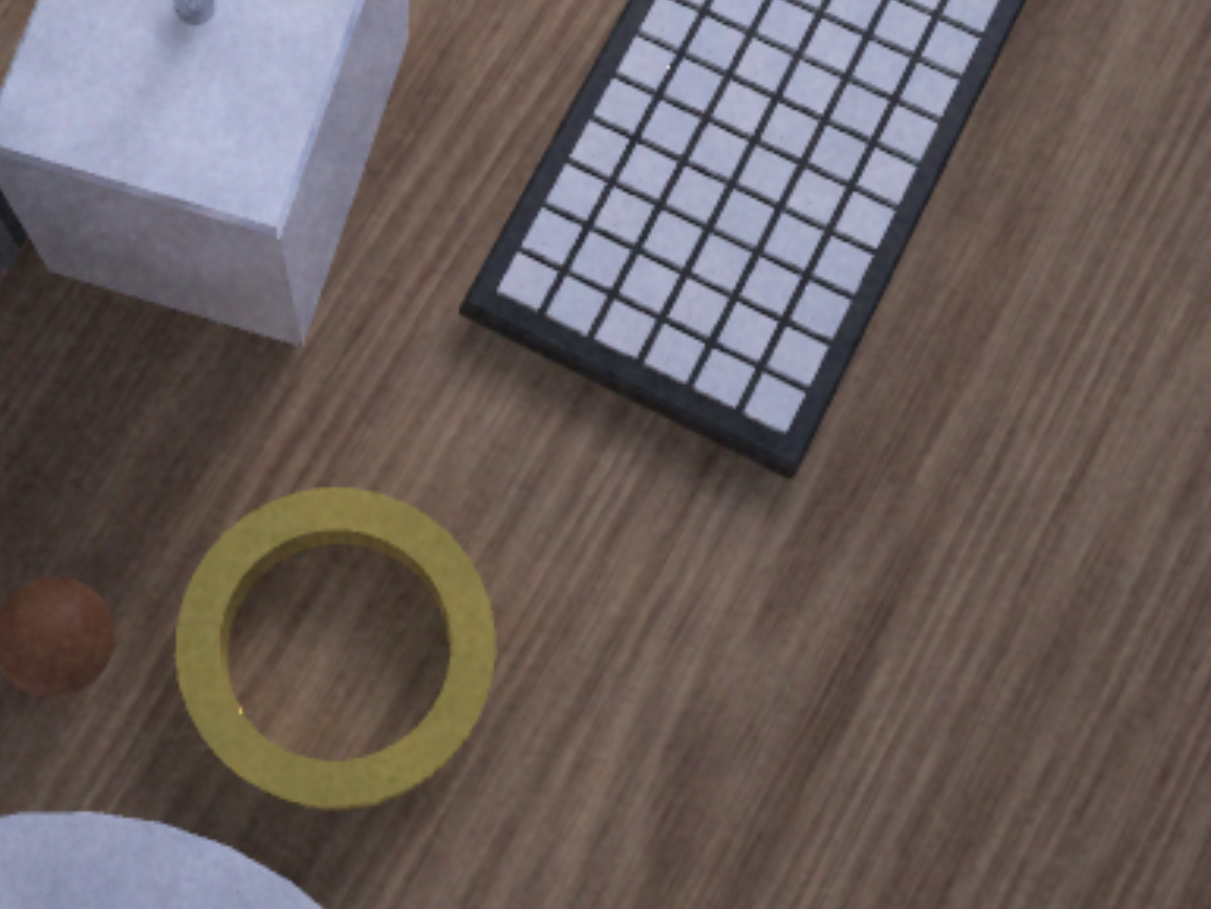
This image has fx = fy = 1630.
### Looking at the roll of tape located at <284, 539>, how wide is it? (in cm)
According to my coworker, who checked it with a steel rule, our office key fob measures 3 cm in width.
10.3

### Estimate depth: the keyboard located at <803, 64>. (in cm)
58.9

